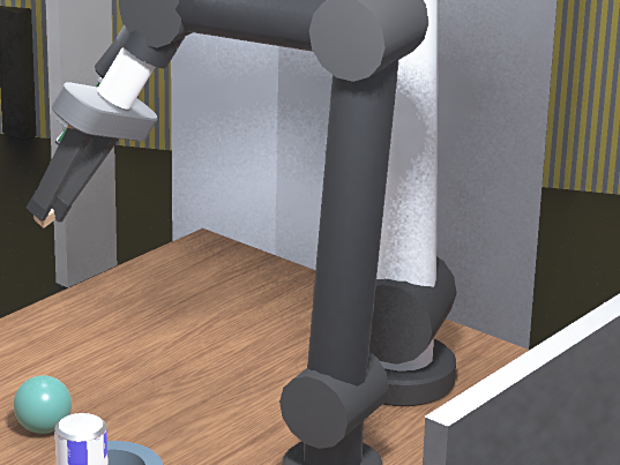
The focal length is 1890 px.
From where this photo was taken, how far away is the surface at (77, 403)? 7.4 feet
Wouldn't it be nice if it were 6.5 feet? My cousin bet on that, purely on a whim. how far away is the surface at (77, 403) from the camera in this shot 7.4 feet
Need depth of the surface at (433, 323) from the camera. 7.3 feet
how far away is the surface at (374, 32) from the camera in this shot 5.9 feet
